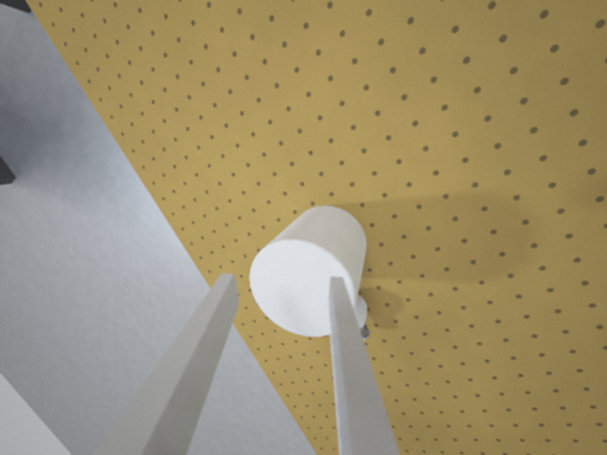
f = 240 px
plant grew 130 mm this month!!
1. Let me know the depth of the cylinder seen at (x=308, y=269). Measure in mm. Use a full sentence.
The camera sees the cylinder seen at (x=308, y=269) at a depth of 130 mm.
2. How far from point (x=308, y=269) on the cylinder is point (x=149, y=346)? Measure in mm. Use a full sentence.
In the real scene, point (x=308, y=269) on the cylinder and point (x=149, y=346) are separated by 1846 mm, point to point.
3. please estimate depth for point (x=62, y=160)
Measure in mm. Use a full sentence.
Point (x=62, y=160) sits 1187 mm from the camera.
